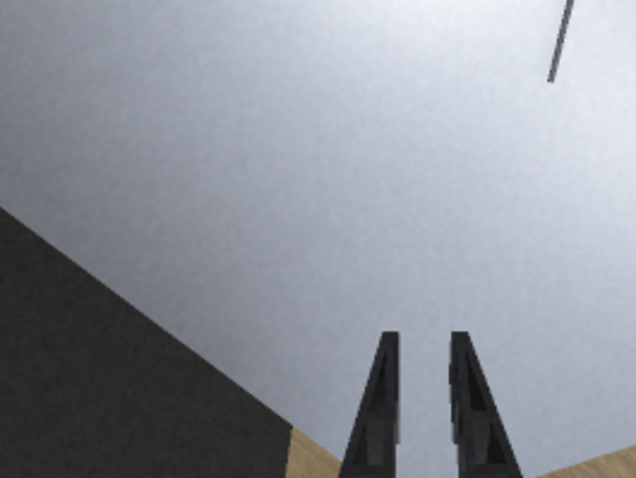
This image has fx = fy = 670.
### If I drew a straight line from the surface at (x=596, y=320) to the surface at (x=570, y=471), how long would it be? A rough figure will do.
200 centimeters

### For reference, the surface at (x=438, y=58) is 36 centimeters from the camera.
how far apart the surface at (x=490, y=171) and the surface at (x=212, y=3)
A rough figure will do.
19 centimeters

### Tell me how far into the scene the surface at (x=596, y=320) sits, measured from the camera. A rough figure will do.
50 centimeters

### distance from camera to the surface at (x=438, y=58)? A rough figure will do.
36 centimeters

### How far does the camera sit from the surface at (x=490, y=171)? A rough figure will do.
41 centimeters

